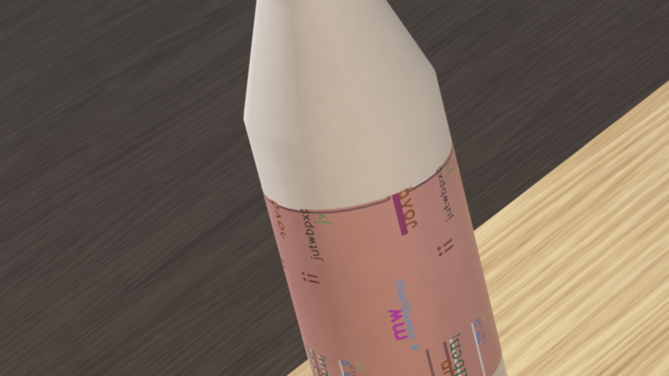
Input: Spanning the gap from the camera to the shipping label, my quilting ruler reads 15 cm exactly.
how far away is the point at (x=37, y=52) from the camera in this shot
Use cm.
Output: 396.4 cm
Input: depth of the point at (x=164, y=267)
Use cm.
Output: 330.5 cm
